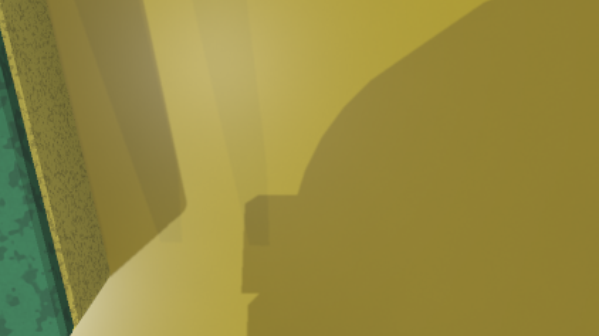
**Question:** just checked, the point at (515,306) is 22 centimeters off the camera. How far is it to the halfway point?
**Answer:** 11 centimeters.

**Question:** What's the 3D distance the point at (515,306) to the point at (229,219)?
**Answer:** 9.9 centimeters.

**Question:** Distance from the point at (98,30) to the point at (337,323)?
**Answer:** 12.2 centimeters.

